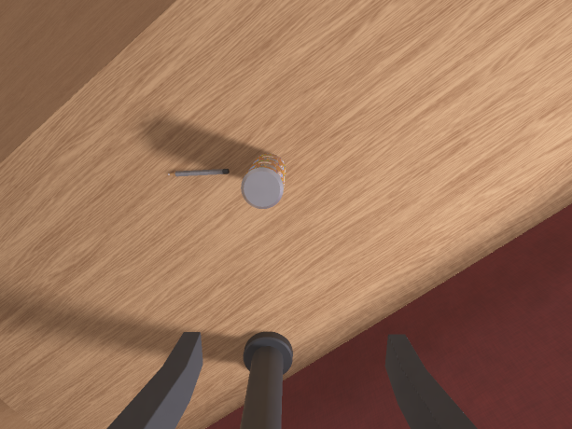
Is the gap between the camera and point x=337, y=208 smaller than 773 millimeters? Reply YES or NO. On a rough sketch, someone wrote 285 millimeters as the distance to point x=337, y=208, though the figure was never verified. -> YES
